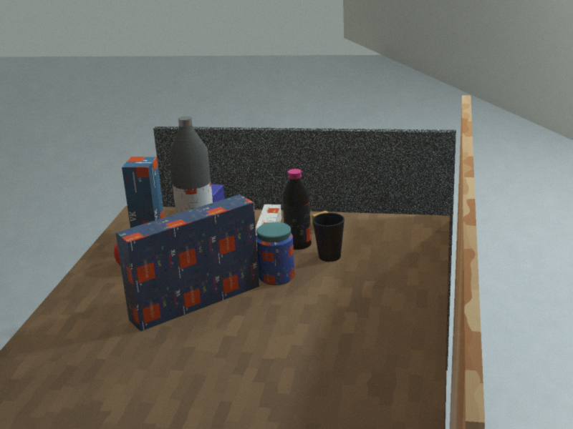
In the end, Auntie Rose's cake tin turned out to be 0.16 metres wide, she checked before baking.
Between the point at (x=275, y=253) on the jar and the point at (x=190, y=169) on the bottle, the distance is 0.3 metres.
